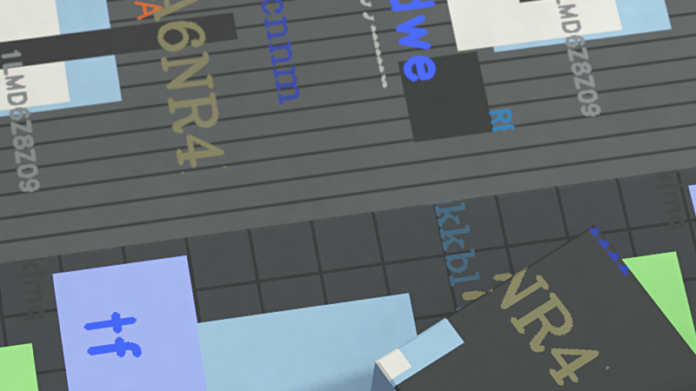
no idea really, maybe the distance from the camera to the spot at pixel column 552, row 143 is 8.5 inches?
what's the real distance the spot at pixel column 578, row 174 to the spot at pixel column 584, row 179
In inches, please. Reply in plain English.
Just about 0.2 inches.
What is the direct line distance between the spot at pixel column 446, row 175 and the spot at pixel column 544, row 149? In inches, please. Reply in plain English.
Somewhere around 2.5 inches.
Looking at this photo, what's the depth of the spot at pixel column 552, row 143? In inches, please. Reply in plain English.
Roughly 62.5 inches.
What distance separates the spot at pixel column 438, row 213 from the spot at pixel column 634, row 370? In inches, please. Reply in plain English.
Around 4.5 inches.
